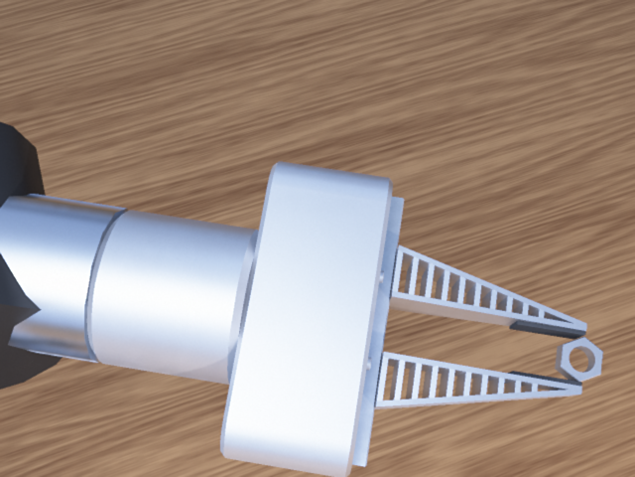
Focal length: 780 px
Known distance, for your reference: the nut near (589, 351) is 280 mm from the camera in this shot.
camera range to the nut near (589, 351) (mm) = 280
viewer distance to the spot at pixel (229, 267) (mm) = 263
